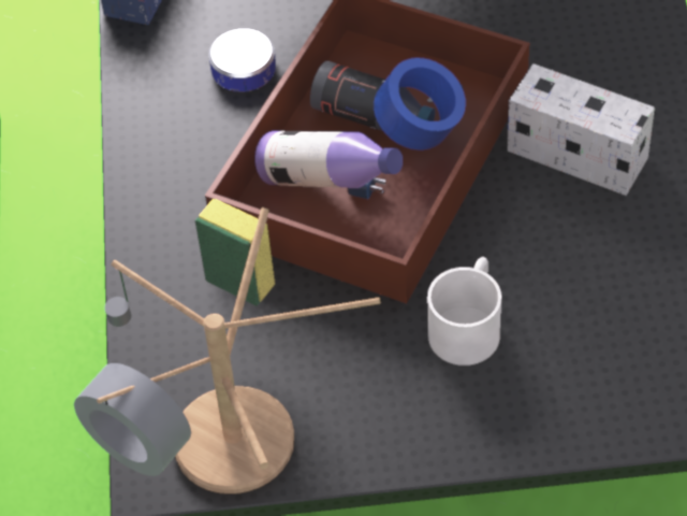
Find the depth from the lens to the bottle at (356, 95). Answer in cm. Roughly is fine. 233
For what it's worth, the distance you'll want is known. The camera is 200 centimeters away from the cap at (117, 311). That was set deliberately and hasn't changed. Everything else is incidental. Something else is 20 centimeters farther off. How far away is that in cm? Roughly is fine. 220
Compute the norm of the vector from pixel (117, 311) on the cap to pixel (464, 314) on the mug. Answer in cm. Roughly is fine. 43
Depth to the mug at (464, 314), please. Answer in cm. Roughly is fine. 219
